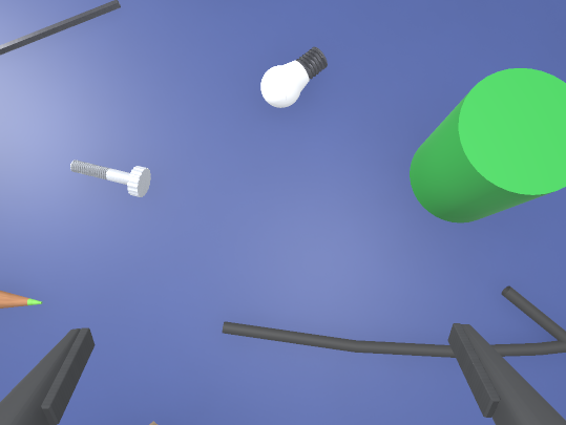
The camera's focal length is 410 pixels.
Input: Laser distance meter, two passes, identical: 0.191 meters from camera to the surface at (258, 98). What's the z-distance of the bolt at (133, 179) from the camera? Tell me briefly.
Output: 0.172 meters from the camera.
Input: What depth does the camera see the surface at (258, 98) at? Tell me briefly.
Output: 0.191 meters.
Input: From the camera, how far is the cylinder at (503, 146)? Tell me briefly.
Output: 0.128 meters from the camera.
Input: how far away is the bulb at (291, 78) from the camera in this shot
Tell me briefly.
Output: 0.175 meters from the camera.
